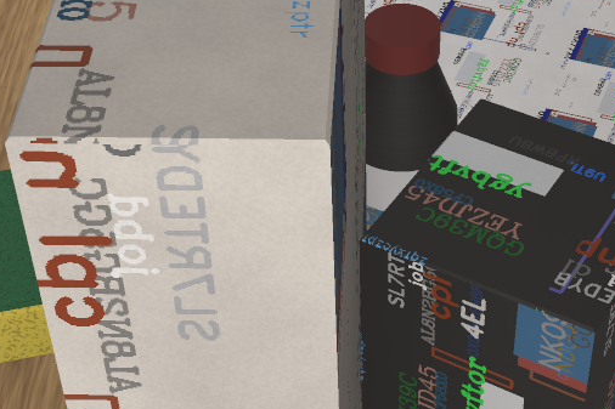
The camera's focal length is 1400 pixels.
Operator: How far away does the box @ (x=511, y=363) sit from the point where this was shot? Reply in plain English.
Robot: The distance from the camera to the box @ (x=511, y=363) is 38.2 cm.
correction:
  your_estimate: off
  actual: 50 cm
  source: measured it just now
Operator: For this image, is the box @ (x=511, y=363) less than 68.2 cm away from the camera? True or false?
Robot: True
